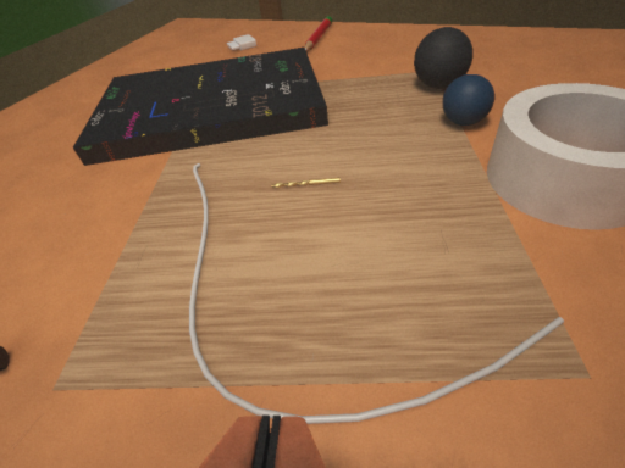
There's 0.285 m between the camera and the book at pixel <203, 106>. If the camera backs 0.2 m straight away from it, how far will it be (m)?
0.485
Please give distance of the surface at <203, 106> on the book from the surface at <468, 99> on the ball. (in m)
0.19
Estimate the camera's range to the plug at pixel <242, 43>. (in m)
0.402
